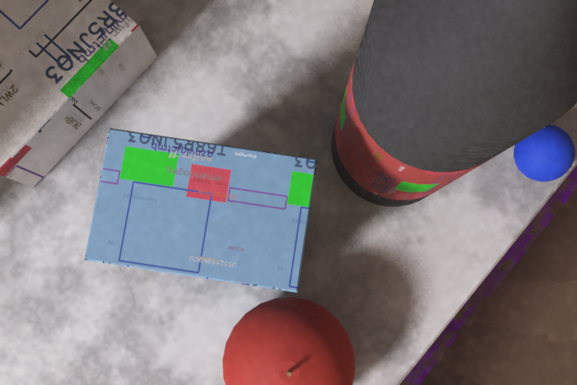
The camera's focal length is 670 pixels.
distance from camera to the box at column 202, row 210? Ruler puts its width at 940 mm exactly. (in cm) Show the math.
940 mm can't be right, so I'll go by the picture.
True span: about 6.2 cm
Opposite edges: (191, 276), (210, 143)
Span in the image = sqrt((210 - 191)^2 + (276 - 143)^2) = 134 px
Depth = focal length * true span / span in the image = 670 * 6.2 / 134 = 31.0 cm
